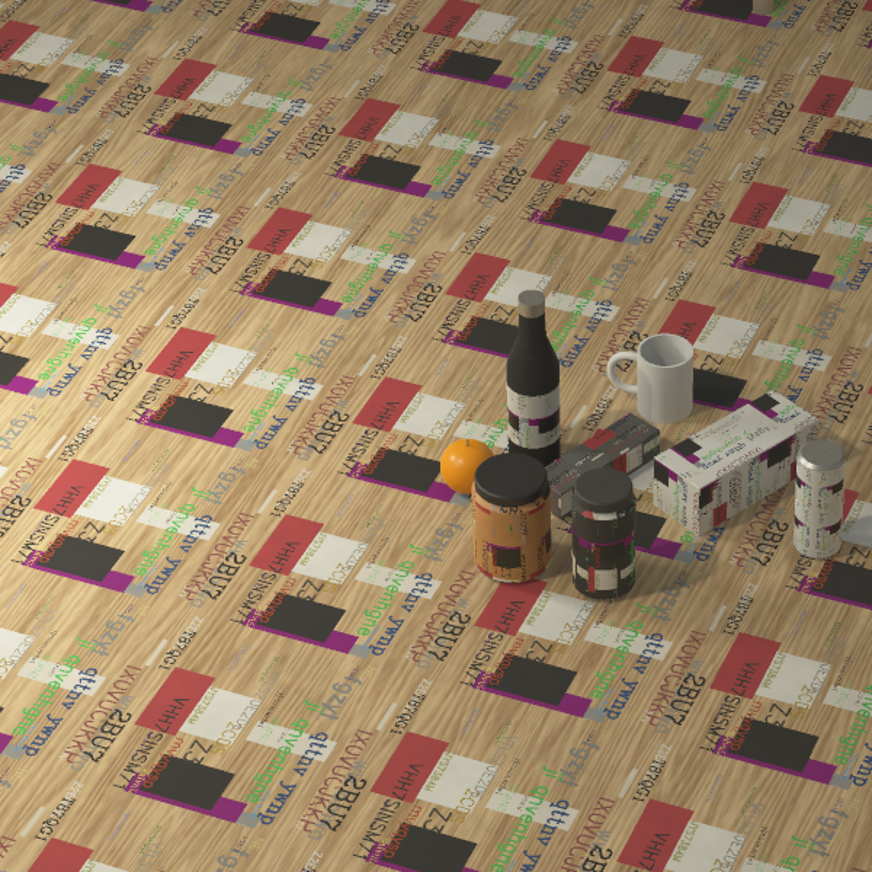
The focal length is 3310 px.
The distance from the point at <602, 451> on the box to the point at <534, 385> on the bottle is 12 centimeters.
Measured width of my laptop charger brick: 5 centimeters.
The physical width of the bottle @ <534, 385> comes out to 6 centimeters.
